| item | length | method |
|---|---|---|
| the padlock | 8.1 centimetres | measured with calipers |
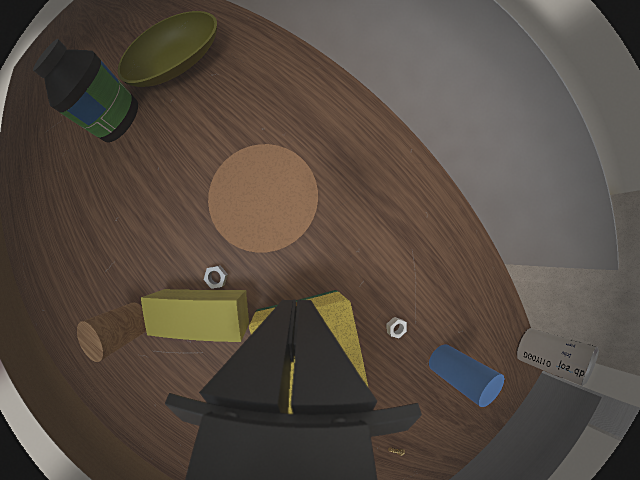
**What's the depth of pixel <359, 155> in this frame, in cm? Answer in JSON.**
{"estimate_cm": 18.6}

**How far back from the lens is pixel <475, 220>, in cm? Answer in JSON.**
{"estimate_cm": 20.5}

